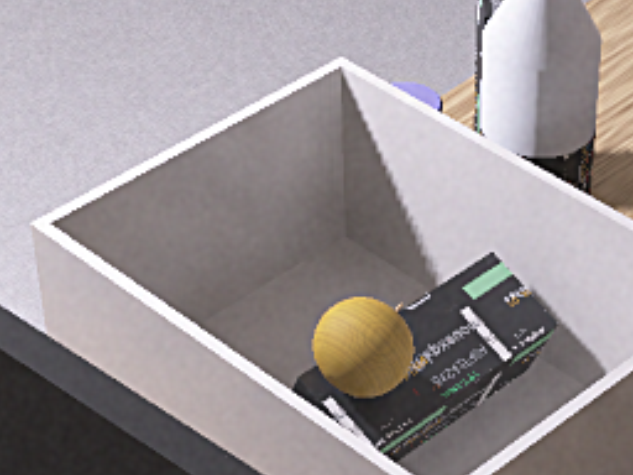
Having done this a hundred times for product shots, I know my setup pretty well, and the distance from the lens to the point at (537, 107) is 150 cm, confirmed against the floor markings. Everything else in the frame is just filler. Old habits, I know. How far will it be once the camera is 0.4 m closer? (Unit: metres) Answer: 1.1 m
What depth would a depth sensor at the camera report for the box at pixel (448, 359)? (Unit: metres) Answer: about 1.47 m
